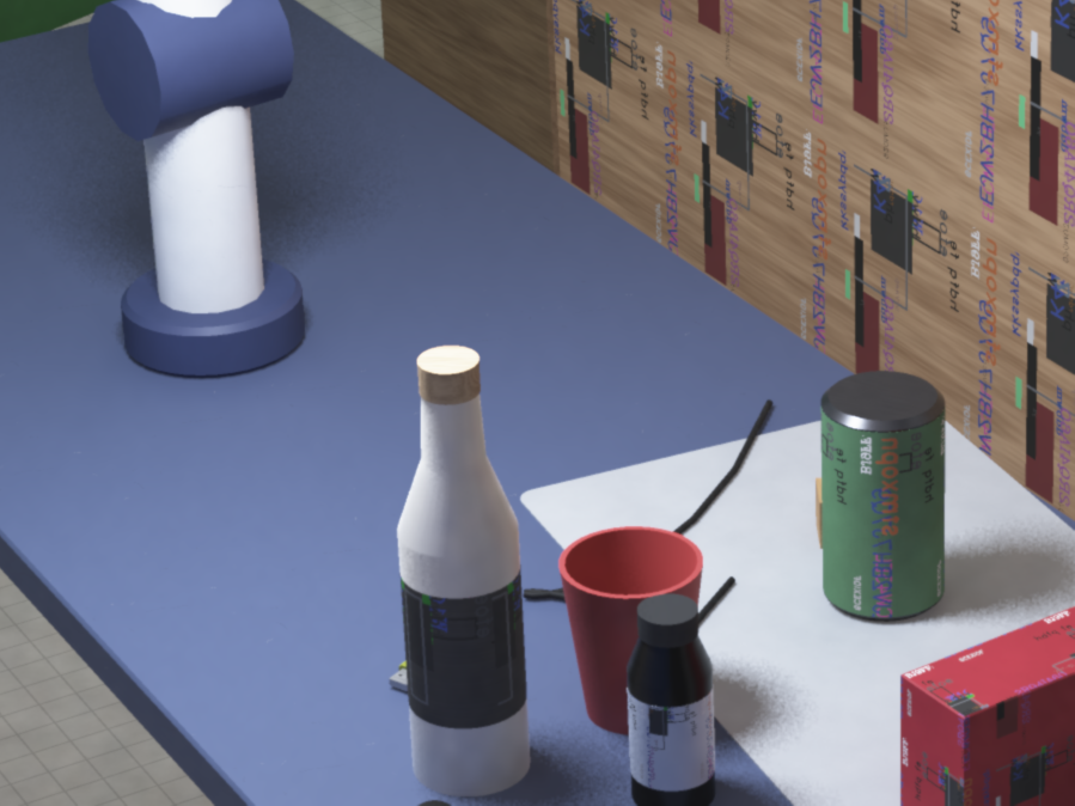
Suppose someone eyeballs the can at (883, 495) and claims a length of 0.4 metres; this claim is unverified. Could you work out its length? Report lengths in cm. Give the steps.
Depth ~ 202.1 cm
Edges: (882, 371), (882, 621)
Size in the image = 621 - 371 = 250 px
Focal length ~ 3760 px
True size = depth * size in the image / focal length = 202.1 * 250 / 3760 = 13.4 cm
